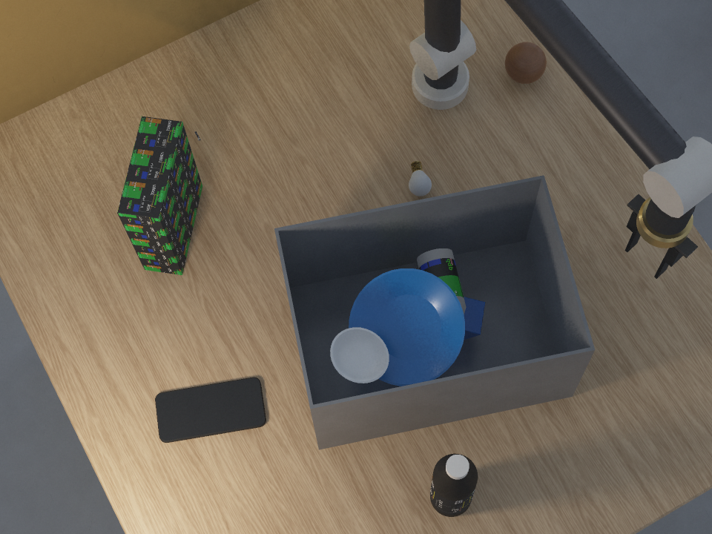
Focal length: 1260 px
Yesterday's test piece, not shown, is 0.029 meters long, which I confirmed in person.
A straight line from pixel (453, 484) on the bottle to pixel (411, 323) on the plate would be 0.23 meters long.
